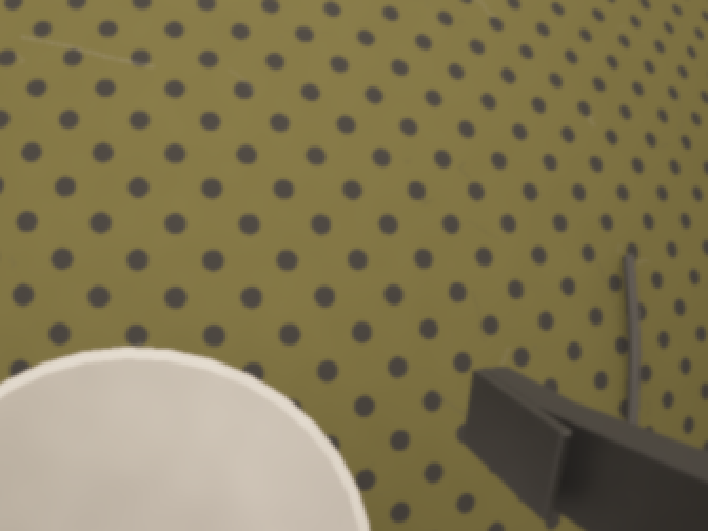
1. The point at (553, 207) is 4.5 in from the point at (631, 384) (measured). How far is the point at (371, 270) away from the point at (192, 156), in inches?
Roughly 4.3 in
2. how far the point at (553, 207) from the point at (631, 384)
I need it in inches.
4.5 in
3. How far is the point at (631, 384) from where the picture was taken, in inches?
Roughly 14.7 in
